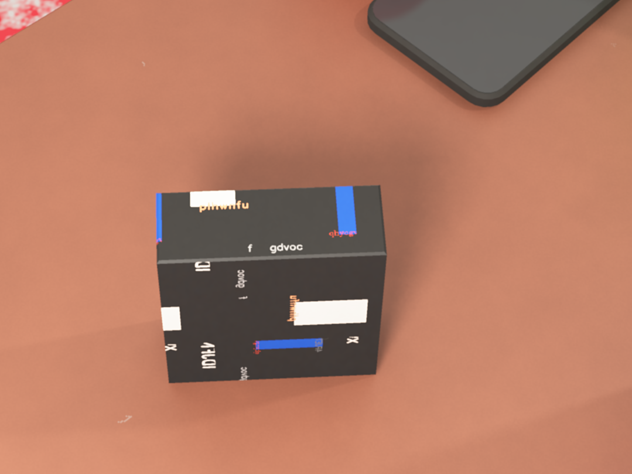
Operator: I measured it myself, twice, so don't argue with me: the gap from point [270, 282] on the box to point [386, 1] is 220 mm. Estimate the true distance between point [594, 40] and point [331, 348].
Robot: 228 mm
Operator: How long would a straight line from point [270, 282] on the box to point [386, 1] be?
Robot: 220 mm
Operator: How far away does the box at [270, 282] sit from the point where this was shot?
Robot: 693 mm
